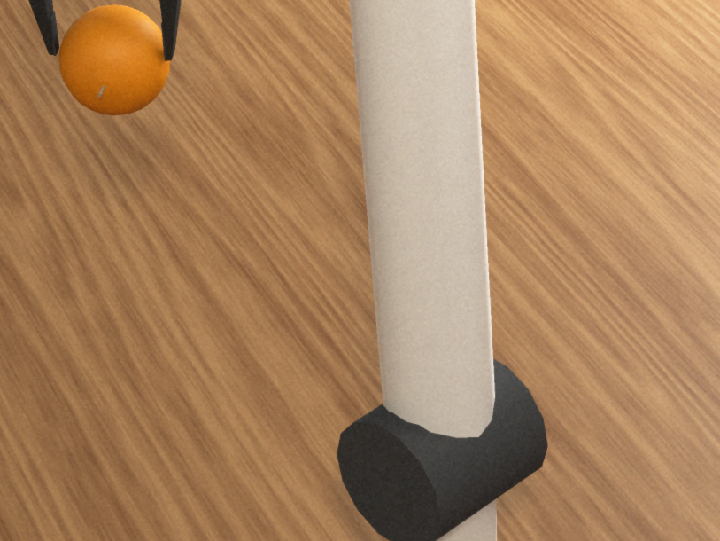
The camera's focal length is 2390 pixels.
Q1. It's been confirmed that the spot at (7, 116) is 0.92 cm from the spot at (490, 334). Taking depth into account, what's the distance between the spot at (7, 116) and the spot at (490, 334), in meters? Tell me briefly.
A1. I think there's been a mix-up: it looks like 0.92 m, not 0.92 cm.

